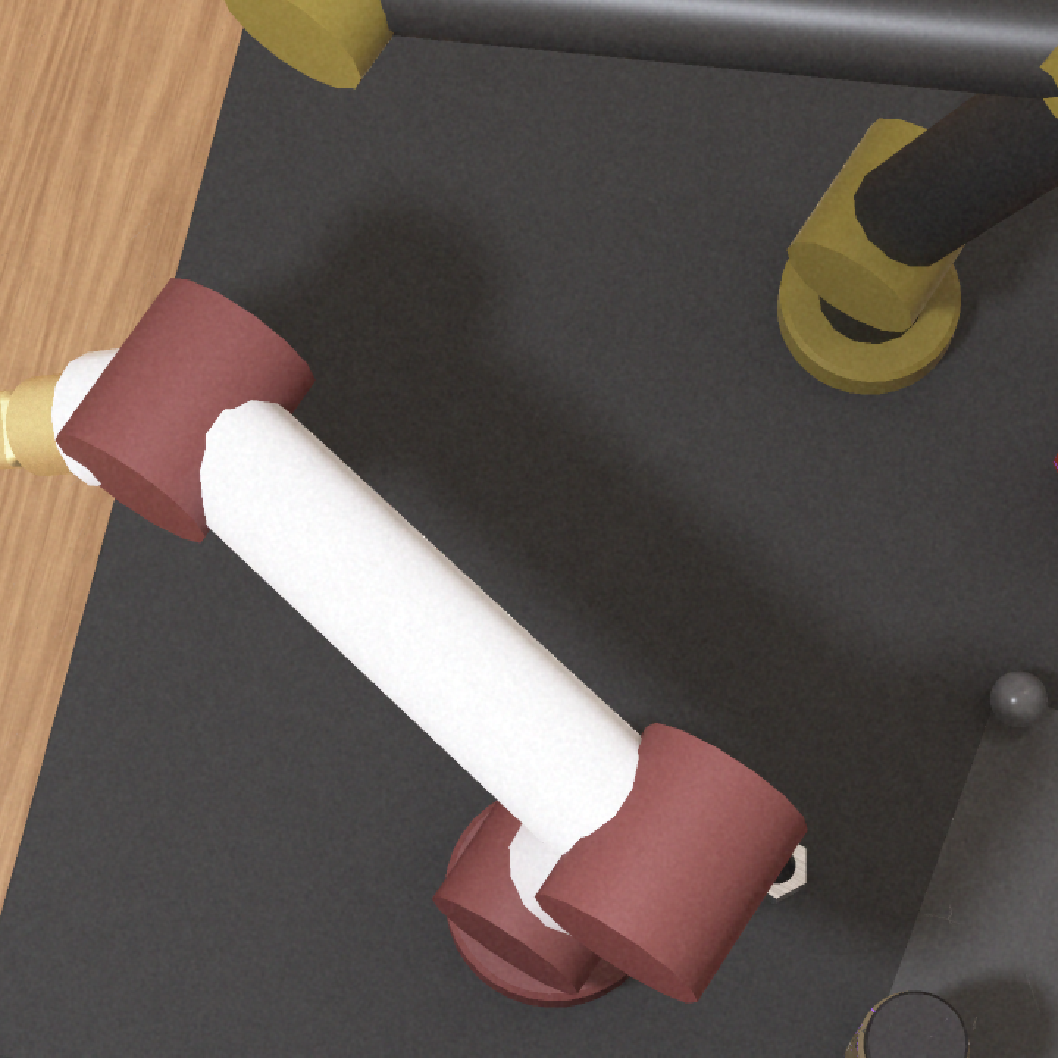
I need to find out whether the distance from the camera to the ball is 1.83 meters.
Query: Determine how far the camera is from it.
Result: About 2.36 meters.
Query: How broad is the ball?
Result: About 0.04 meters.
